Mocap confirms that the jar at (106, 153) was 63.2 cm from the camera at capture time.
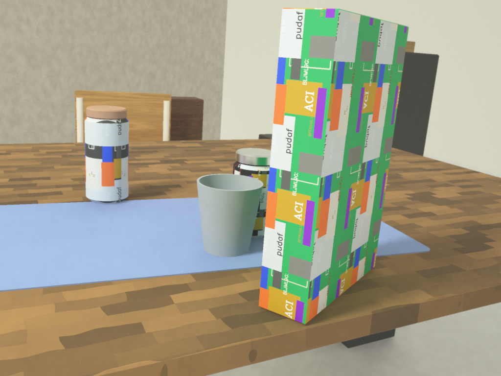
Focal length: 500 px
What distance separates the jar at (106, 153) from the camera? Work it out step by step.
Distance from the camera = 63.2 cm (from the question)
No estimate is needed, so the answer is 63.2 cm.
